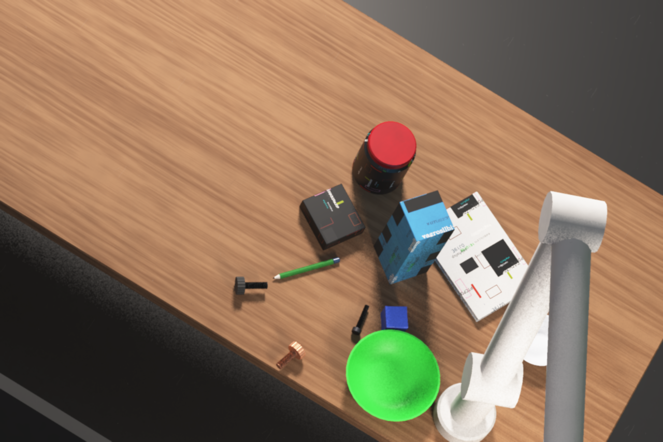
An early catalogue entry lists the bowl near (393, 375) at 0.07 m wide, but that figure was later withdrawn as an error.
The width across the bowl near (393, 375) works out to 0.15 m.
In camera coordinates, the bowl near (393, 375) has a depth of 4.52 m.
